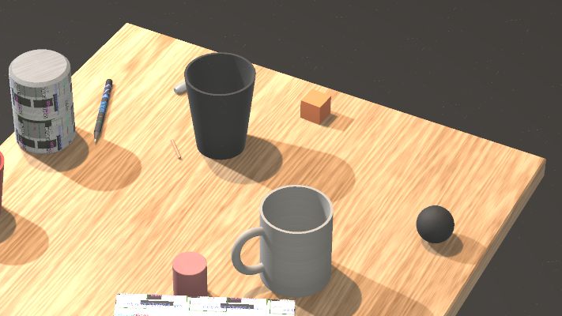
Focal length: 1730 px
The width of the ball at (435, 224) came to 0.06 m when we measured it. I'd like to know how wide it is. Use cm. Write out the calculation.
True span ~ 6.0 cm (from the question)
There's nothing to calculate: the width is 6.0 cm.
